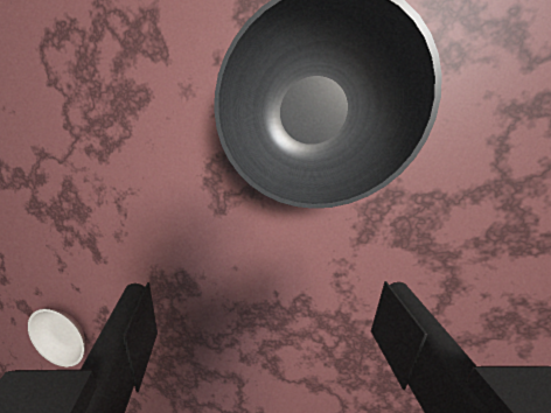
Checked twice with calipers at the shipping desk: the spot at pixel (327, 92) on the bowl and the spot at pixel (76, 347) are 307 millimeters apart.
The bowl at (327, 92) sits 150 millimeters from the camera.
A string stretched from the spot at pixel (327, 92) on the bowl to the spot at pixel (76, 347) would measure 307 millimeters.
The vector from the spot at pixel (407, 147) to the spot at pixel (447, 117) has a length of 46 millimeters.
